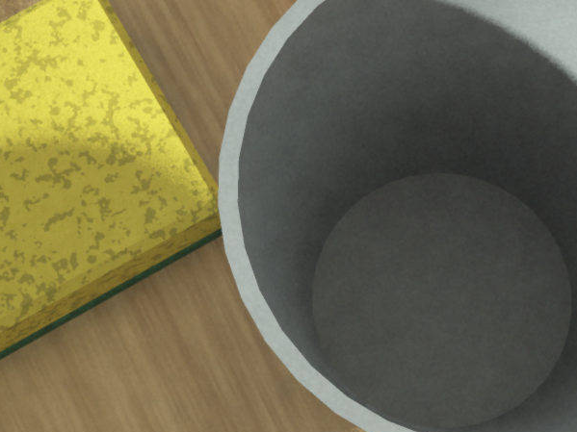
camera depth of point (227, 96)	35.1 cm
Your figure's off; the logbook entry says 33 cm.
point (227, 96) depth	33 cm
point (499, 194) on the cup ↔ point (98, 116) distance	8.1 cm
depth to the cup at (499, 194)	32.1 cm
